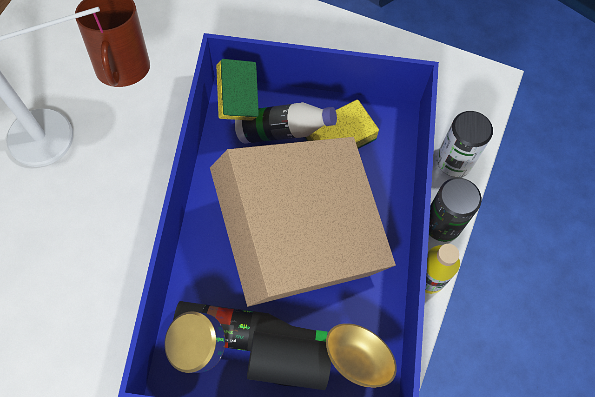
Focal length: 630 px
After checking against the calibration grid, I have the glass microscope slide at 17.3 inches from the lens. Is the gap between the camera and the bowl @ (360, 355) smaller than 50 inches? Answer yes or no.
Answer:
yes
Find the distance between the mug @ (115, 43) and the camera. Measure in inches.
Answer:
approx. 36.1 inches
